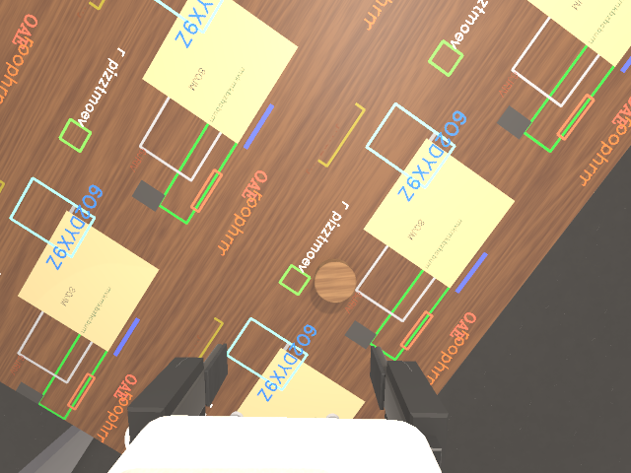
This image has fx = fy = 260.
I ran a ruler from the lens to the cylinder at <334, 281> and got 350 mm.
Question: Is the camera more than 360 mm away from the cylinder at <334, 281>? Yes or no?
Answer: No

